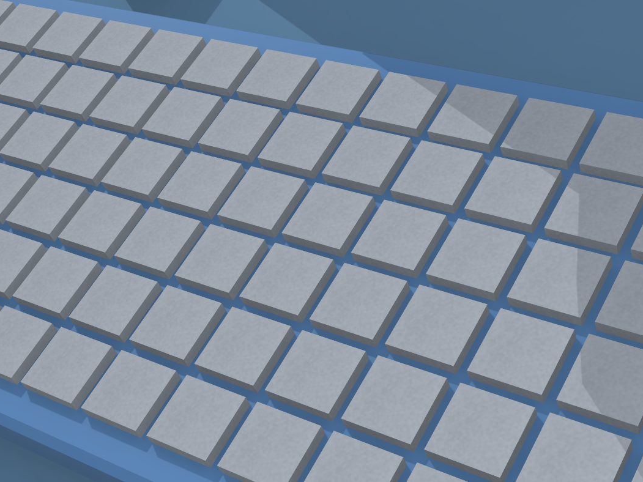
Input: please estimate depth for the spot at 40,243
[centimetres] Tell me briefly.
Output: The range from the camera to the spot at 40,243 is 29.6cm.
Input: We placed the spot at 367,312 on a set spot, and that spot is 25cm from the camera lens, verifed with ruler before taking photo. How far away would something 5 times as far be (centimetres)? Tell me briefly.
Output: It works out to 125cm.
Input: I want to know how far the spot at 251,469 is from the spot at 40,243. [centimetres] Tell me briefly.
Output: Going straight from the spot at 251,469 to the spot at 40,243 covers 9.1cm.
